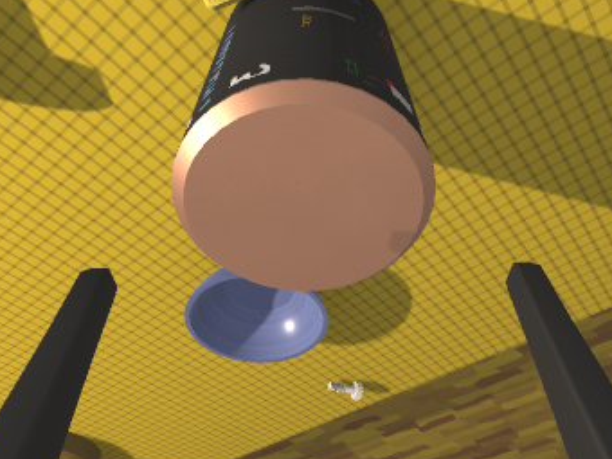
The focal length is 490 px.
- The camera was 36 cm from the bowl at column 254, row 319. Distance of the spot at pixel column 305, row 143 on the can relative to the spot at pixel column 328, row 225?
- 3 cm
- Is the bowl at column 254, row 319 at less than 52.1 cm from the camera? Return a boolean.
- true
